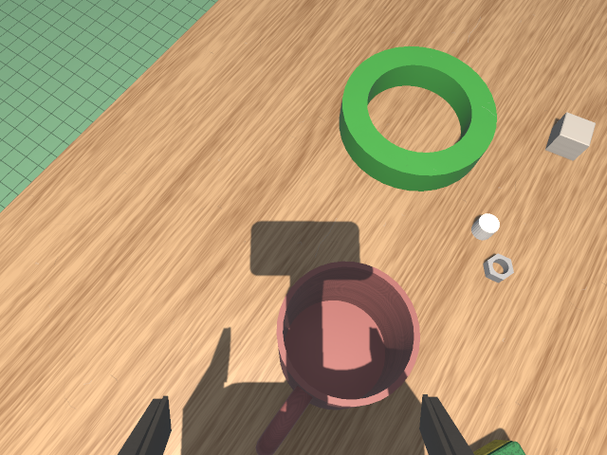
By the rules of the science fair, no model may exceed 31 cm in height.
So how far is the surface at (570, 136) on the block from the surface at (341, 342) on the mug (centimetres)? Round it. 22
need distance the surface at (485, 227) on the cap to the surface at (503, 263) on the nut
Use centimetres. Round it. 3
